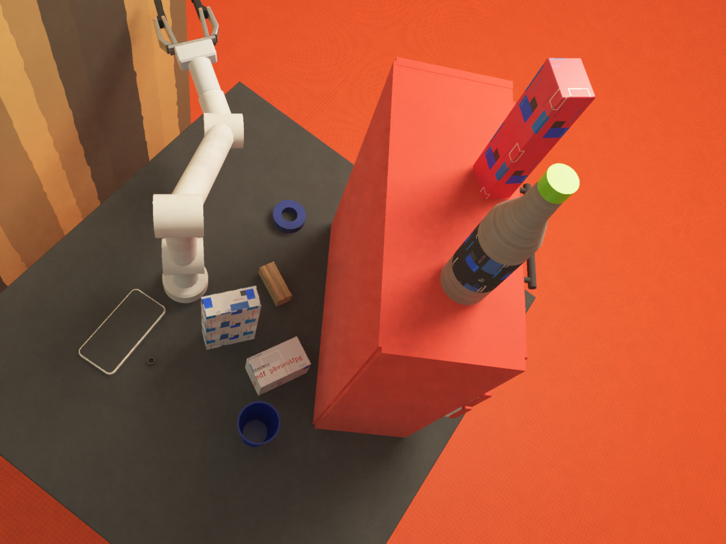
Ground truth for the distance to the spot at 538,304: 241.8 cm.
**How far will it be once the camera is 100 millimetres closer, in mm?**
2318

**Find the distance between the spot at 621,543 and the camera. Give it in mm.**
2125

